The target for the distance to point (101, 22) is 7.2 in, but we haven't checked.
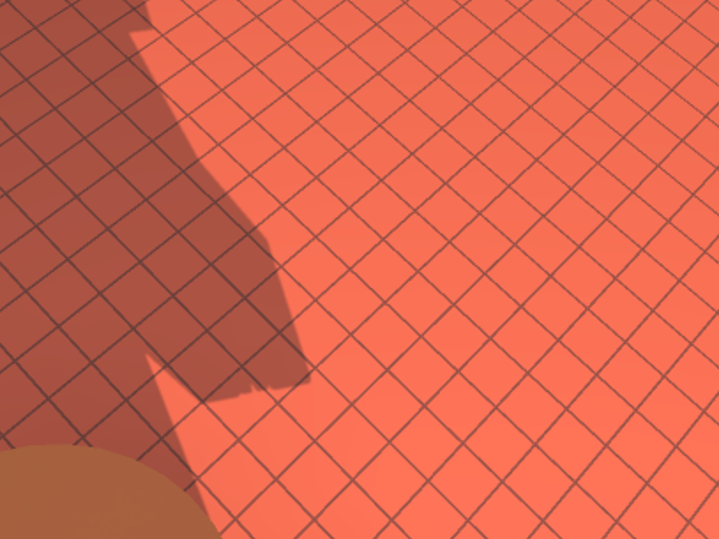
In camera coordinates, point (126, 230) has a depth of 7.1 in.
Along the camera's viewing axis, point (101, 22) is 7.9 in out.
